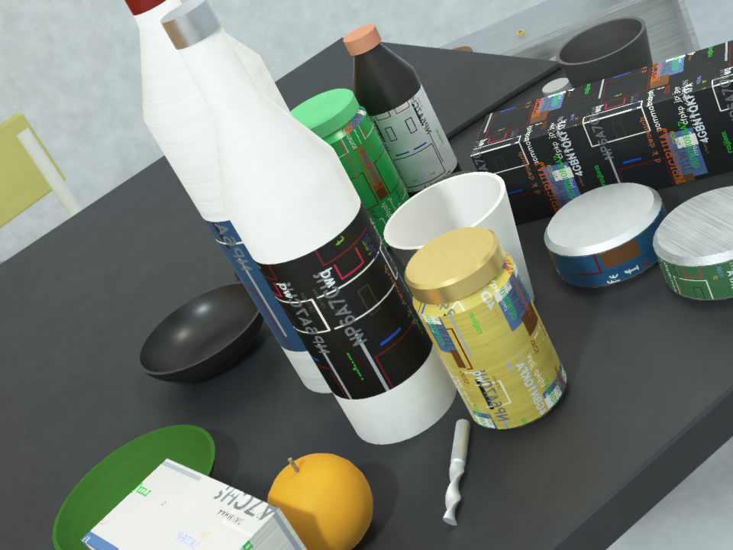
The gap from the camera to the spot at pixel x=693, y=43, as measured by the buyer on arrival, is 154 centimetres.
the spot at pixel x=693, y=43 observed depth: 154 centimetres
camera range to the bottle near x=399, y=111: 76 centimetres
